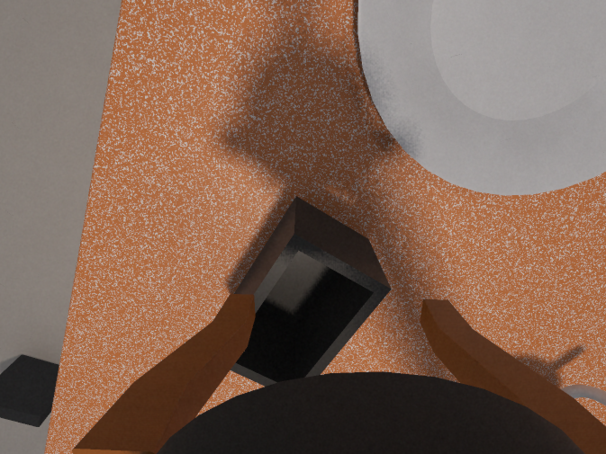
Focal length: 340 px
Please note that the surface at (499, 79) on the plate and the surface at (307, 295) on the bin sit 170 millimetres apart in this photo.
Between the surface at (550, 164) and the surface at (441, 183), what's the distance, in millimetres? It comes to 57 millimetres.
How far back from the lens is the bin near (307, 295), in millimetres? 234 millimetres from the camera.
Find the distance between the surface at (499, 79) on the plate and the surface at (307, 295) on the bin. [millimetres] Straight line: 170 millimetres.
